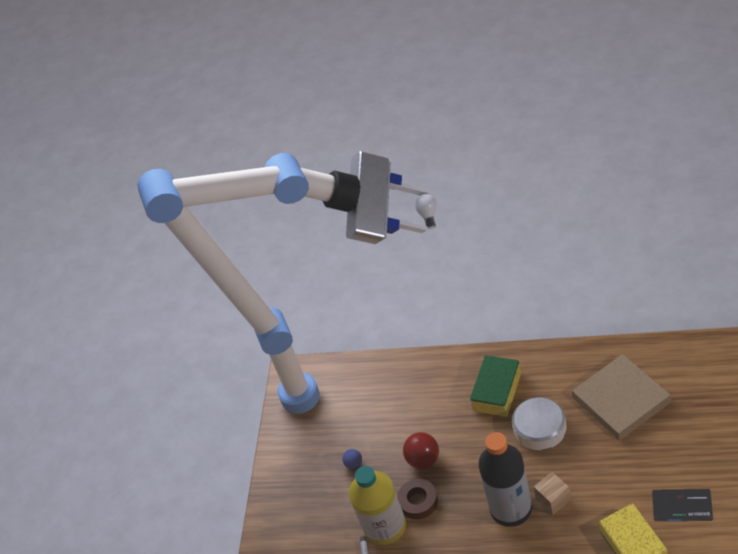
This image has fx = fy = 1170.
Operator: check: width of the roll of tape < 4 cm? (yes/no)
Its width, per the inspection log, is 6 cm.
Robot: No
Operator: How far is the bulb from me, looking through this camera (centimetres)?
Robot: 189 cm
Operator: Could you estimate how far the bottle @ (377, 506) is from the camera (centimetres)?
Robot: 180 cm
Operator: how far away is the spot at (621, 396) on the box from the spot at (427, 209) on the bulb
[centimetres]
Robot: 45 cm
